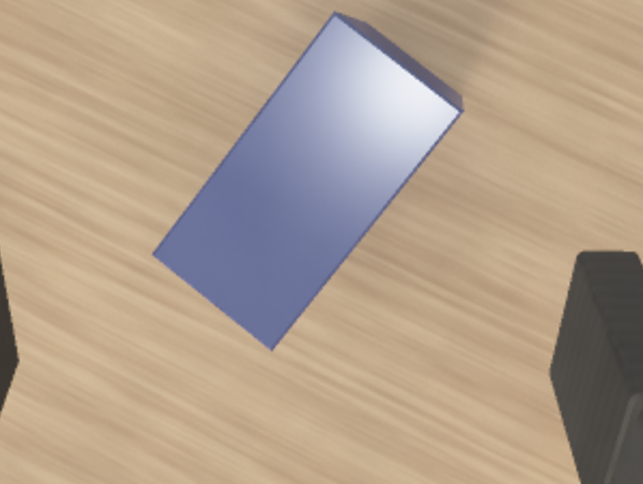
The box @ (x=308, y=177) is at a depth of 22.1cm.
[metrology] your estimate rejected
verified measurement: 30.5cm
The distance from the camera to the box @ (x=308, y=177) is 30.5cm.
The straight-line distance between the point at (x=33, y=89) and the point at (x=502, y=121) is 21.1cm.
